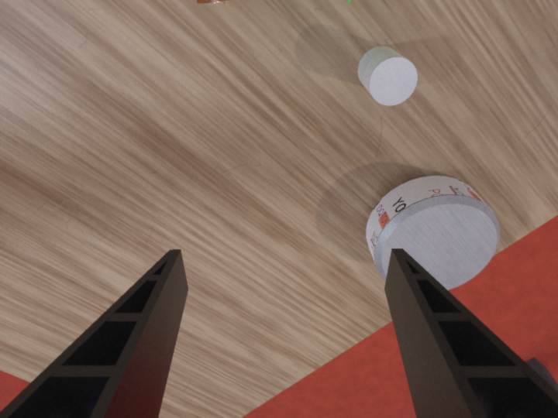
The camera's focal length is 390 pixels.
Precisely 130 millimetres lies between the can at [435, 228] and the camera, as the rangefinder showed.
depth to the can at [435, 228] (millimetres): 130
